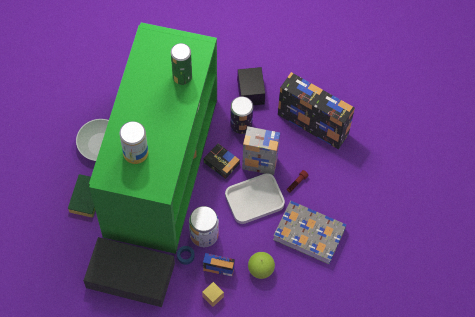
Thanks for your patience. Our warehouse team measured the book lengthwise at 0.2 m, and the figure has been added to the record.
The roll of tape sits 3.56 m from the camera.
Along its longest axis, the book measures 0.2 m.
